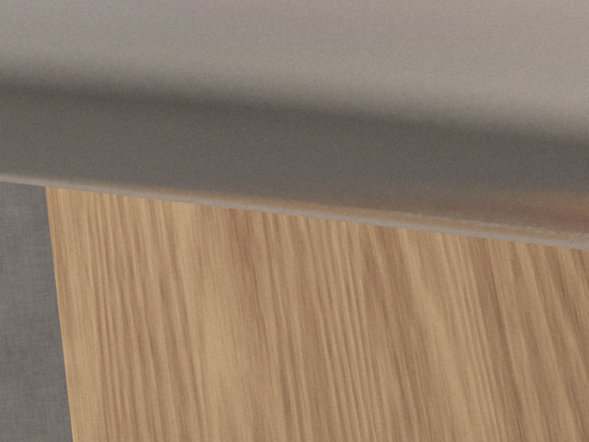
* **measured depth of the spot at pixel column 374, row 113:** 0.185 meters
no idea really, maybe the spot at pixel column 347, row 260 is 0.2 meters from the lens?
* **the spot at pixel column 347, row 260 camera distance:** 0.723 meters
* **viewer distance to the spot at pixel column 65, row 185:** 0.23 meters
